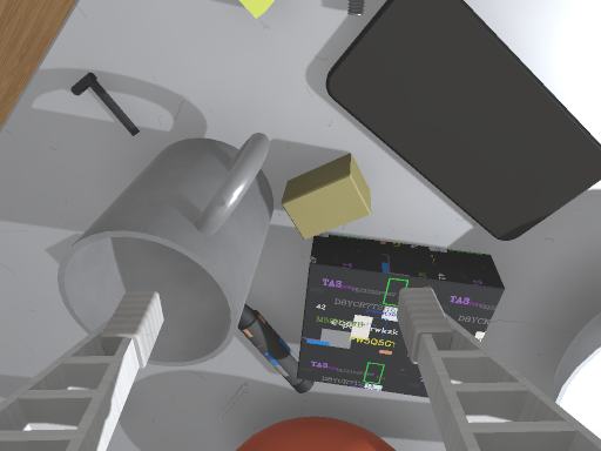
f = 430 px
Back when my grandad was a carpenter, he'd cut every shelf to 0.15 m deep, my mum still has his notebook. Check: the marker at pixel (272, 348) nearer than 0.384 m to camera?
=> Yes.
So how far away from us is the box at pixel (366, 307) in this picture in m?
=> Roughly 0.265 m.
